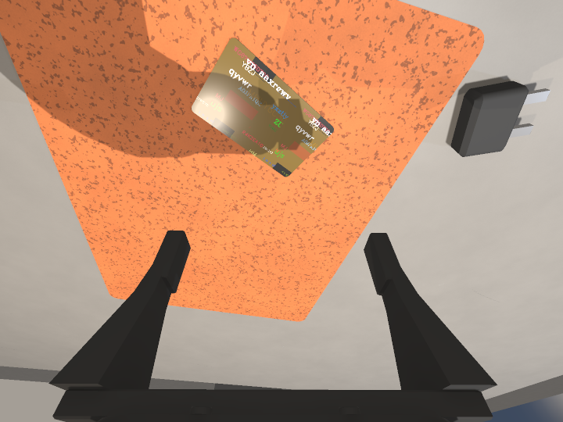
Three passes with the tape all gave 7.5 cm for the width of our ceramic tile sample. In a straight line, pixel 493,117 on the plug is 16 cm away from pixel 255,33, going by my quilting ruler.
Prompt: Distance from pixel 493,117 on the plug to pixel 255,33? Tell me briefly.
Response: I get 16 cm.

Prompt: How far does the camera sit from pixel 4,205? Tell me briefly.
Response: That's 24.3 cm.

